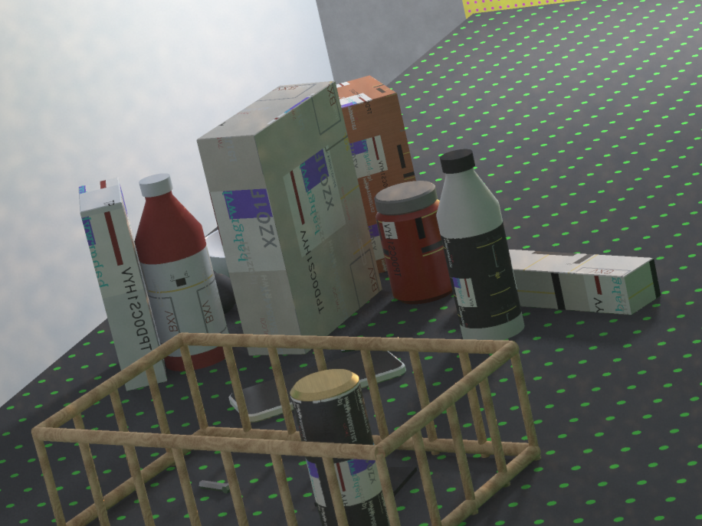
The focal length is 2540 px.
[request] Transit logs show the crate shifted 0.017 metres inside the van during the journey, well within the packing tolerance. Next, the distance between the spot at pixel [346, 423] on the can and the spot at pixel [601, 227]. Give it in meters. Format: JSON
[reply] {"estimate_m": 0.73}
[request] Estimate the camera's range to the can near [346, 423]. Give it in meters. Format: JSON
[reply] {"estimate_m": 1.9}
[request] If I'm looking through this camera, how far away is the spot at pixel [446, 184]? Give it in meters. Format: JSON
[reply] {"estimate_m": 2.28}
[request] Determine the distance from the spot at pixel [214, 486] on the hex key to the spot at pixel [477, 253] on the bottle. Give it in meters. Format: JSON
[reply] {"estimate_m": 0.34}
